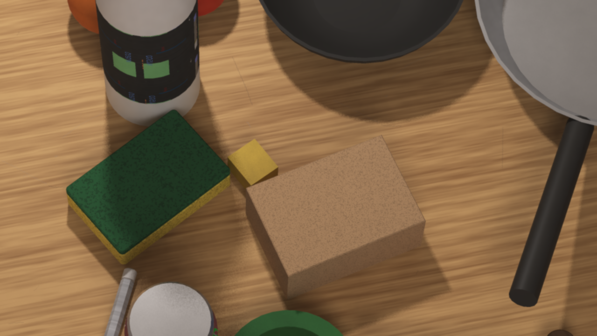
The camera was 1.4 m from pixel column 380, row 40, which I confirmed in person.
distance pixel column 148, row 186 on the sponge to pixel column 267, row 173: 0.07 m
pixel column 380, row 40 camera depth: 1.4 m
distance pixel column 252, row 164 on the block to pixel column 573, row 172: 0.2 m
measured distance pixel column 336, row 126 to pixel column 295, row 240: 0.11 m
